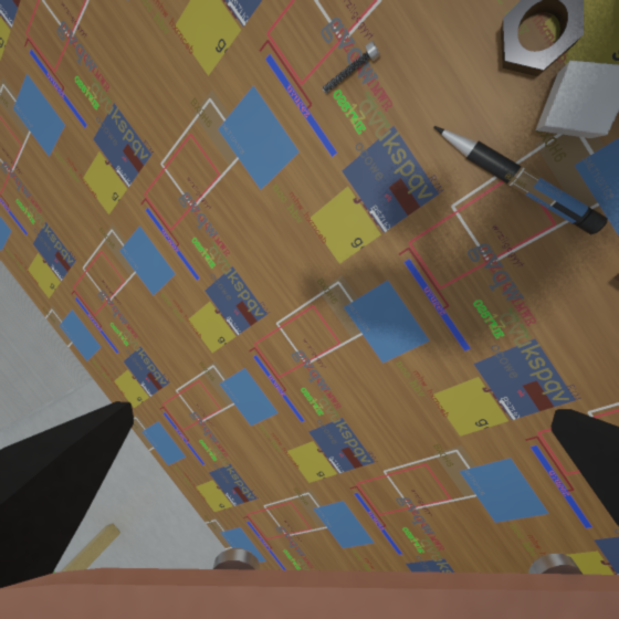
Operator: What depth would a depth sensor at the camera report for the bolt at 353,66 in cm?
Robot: Approx. 21.6 centimetres.
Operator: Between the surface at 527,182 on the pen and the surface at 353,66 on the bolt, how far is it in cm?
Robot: Approx. 12.3 centimetres.
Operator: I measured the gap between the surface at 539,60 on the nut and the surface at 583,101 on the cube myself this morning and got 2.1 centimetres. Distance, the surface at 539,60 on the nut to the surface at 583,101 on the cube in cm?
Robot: 2.1 centimetres.
